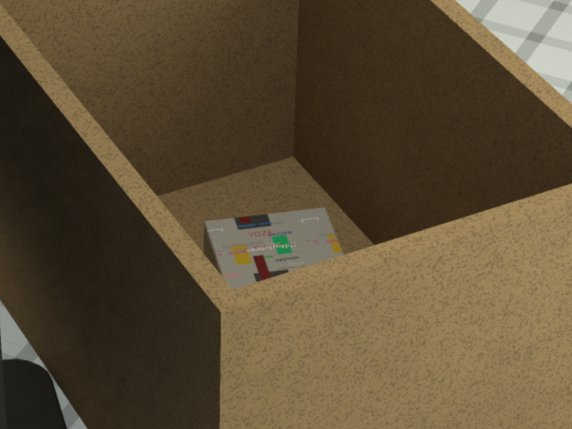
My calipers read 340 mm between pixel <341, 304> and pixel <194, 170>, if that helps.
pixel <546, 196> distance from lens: 945 mm
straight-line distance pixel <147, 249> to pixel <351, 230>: 293 mm
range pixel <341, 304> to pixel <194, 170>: 340 mm
